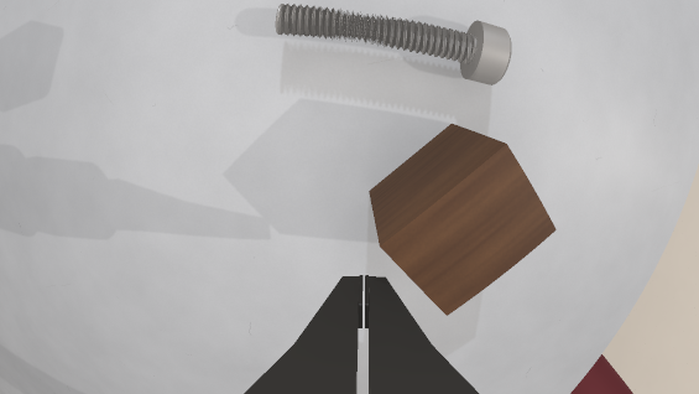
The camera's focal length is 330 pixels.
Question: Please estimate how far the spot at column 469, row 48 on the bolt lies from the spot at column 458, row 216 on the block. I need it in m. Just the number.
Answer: 0.061

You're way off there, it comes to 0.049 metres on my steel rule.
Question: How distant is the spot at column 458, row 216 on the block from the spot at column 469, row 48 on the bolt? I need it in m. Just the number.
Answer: 0.049

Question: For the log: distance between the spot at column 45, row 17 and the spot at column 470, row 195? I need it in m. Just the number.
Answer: 0.177

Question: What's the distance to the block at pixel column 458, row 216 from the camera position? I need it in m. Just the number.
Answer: 0.068

